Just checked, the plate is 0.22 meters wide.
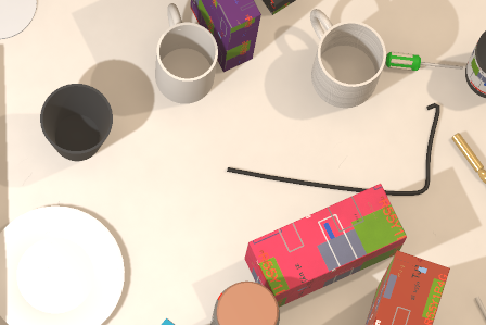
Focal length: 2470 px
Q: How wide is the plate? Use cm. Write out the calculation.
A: Physical size = 22.0 cm (given)
There's nothing to calculate: the width is 22.0 cm.
